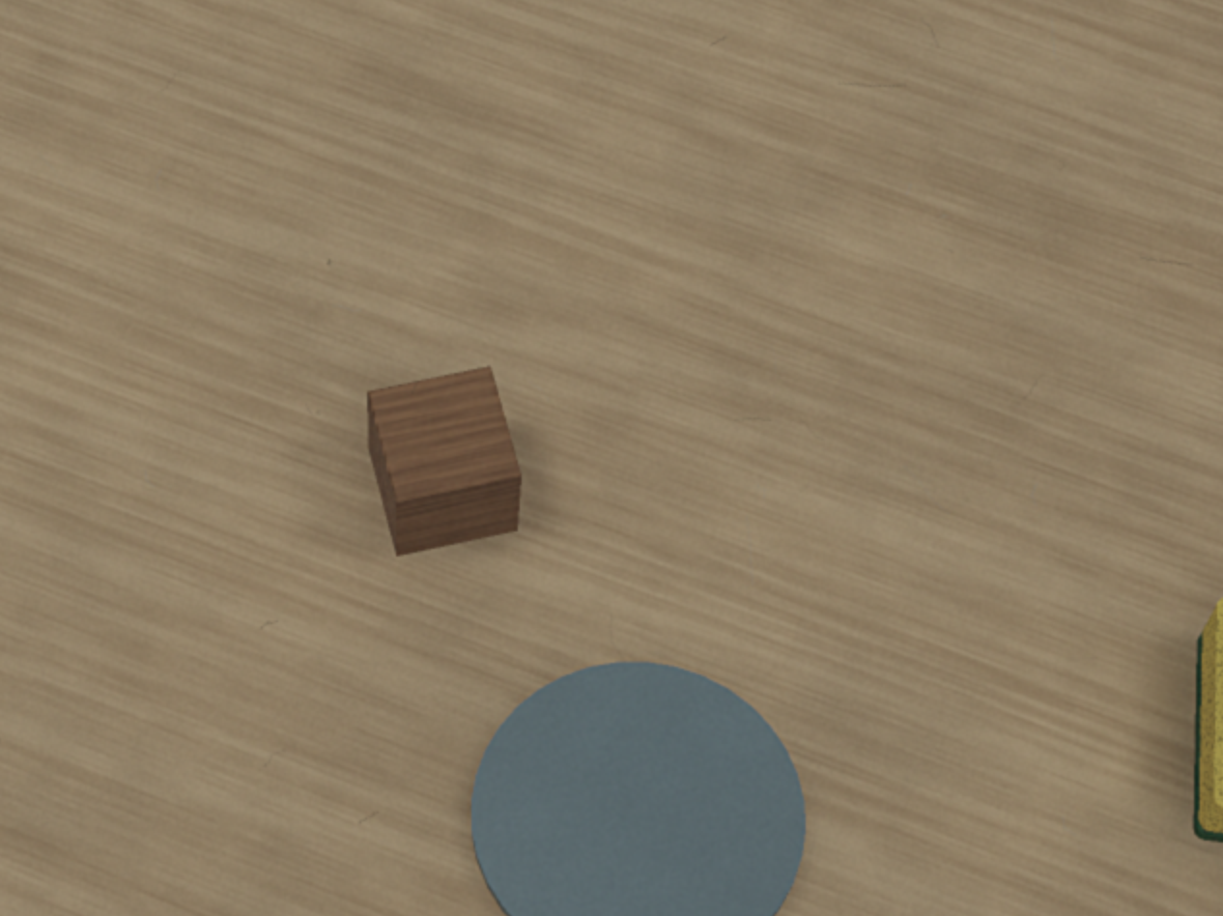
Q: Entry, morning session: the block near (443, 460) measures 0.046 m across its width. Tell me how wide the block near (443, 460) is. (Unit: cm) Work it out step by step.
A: Physical size = 4.6 cm (given)
There's nothing to calculate: the width is 4.6 cm.
